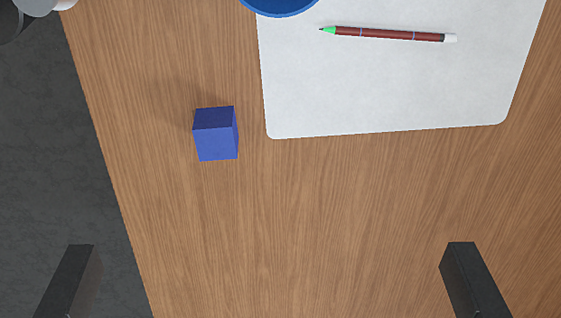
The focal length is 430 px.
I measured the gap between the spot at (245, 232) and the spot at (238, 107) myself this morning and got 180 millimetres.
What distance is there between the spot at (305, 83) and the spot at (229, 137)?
around 87 millimetres

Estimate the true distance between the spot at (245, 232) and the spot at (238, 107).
180 millimetres

